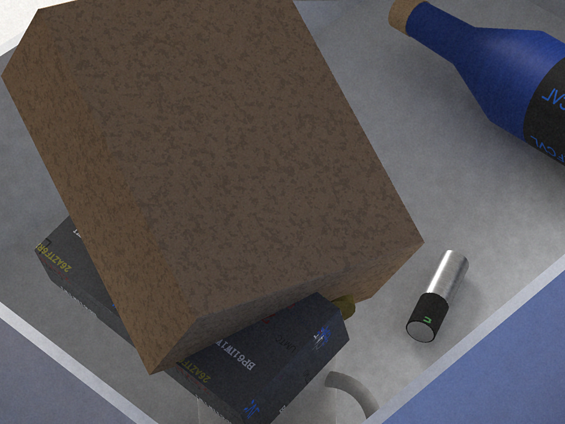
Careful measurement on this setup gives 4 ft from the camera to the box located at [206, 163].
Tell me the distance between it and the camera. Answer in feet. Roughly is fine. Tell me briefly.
From what you told me, 4 ft.

